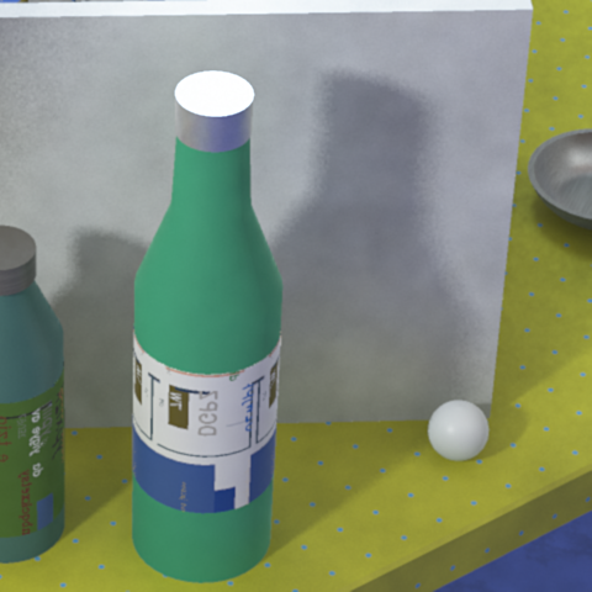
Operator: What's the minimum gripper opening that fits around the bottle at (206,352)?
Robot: My estimate is 0.06 m.
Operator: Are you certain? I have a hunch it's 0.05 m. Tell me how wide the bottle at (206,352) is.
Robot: 0.06 m or so.
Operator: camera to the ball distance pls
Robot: It's roughly 1.35 m from the lens.
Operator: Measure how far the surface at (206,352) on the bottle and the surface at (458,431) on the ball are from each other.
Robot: They're about 0.17 m apart.
